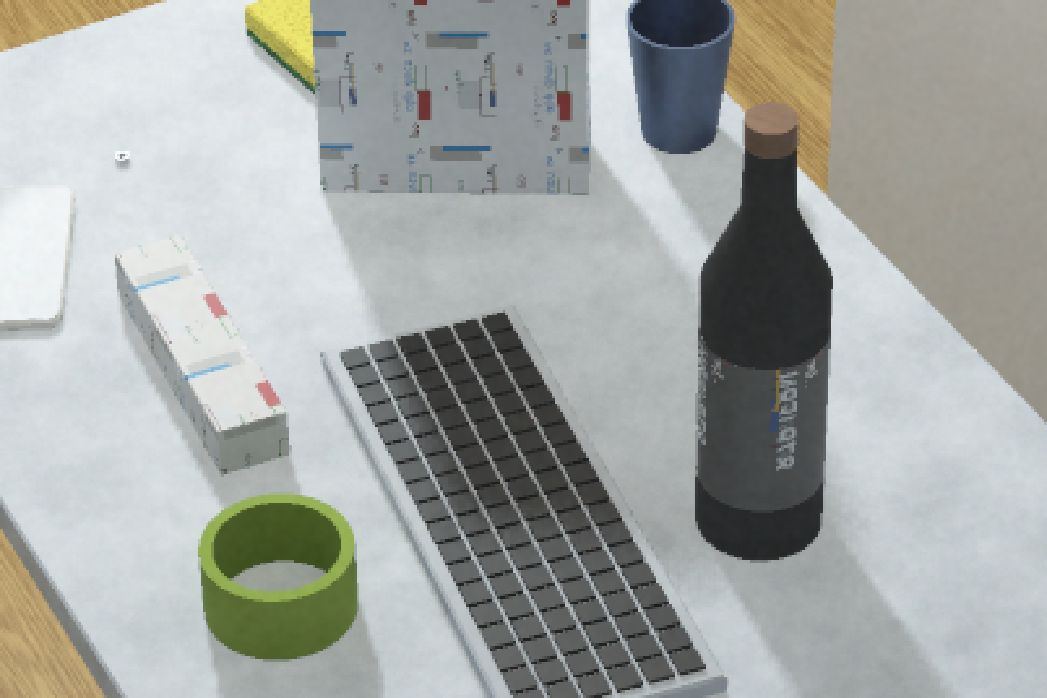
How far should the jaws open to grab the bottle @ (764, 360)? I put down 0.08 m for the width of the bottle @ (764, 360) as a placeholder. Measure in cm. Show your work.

Distance from the camera ≈ 223.0 cm
Endpoints: (698, 329), (828, 332)
Apparent size = sqrt((828 - 698)^2 + (332 - 329)^2) = 130 px
Focal length ≈ 3900 px
Physical size = distance from the camera * apparent size / focal length = 223.0 * 130 / 3900 = 7.4 cm
